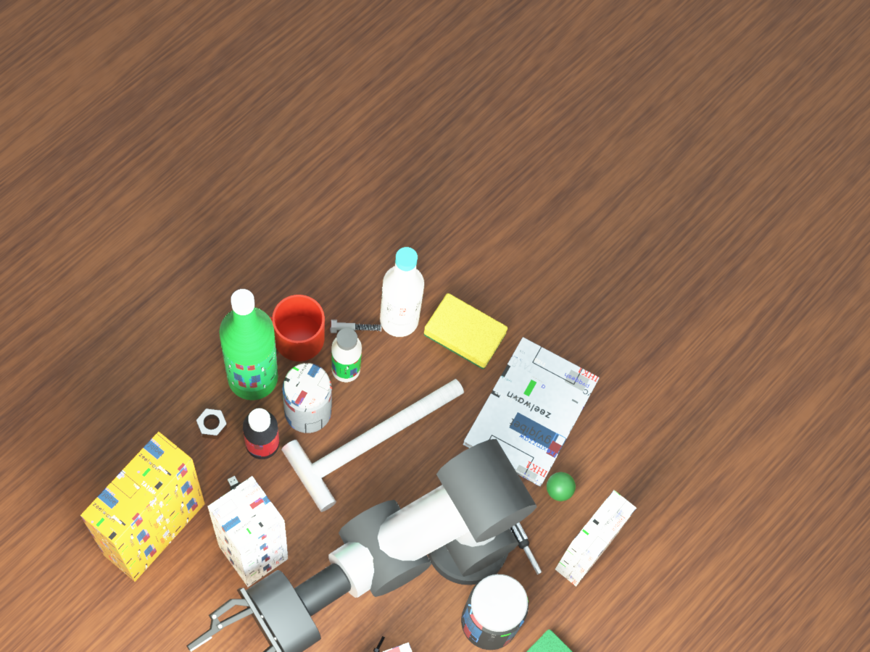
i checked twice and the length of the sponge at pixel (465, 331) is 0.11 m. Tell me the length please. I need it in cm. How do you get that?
Physical size = 11.0 cm, as given
No estimate is needed, so the answer is 11.0 cm.
